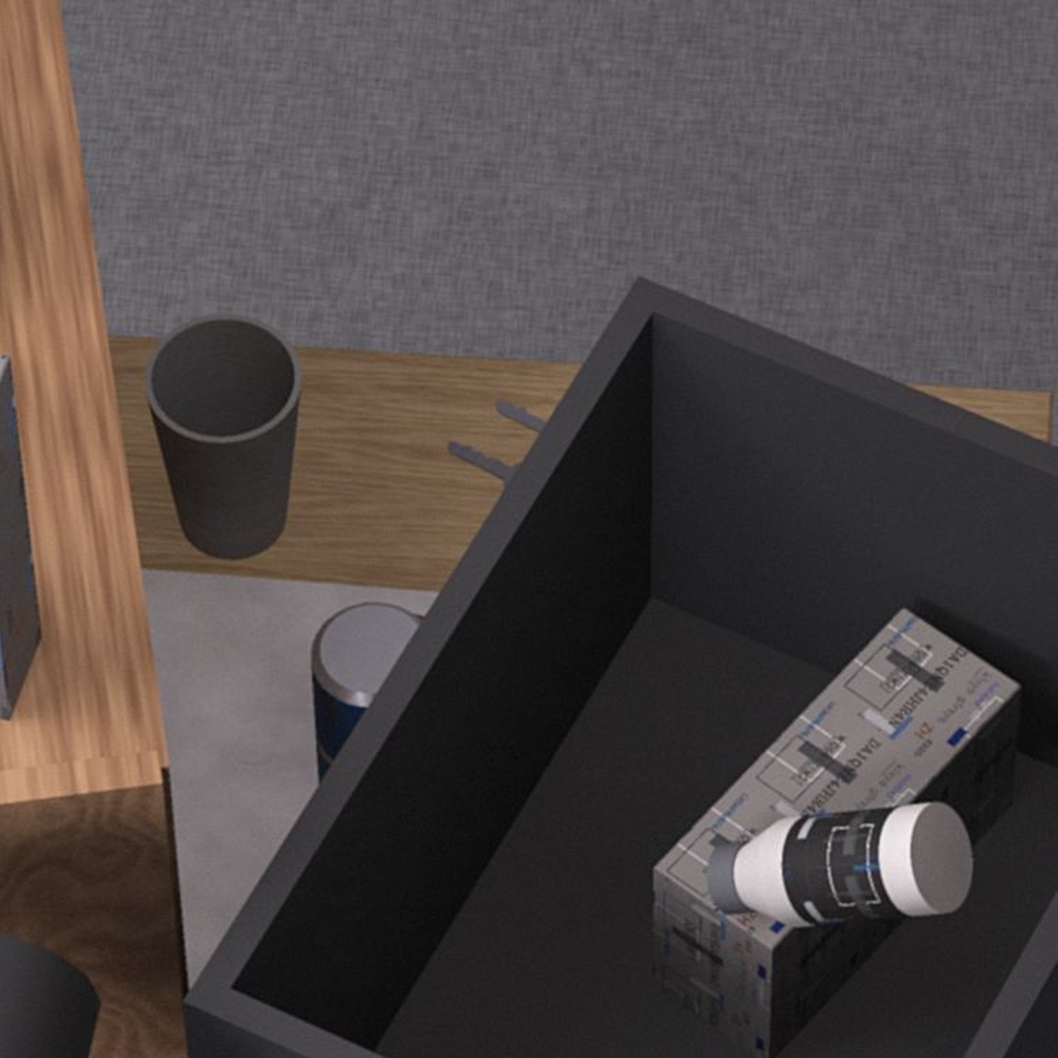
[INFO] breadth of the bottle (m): 0.04
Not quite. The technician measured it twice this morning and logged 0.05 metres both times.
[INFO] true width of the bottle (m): 0.05
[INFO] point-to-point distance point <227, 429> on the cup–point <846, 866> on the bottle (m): 0.49
